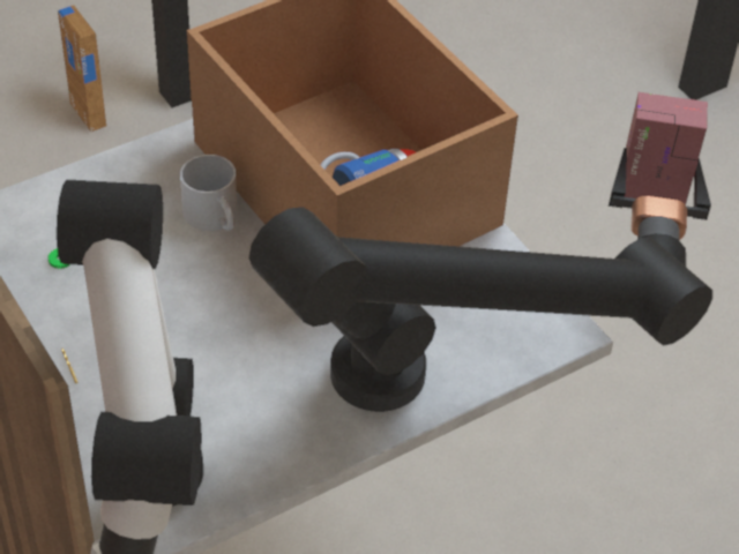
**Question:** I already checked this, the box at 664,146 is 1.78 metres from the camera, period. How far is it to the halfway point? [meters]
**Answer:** 0.89 metres.

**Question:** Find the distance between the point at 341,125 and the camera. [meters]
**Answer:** 2 metres.

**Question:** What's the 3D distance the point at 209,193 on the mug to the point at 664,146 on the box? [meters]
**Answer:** 0.51 metres.

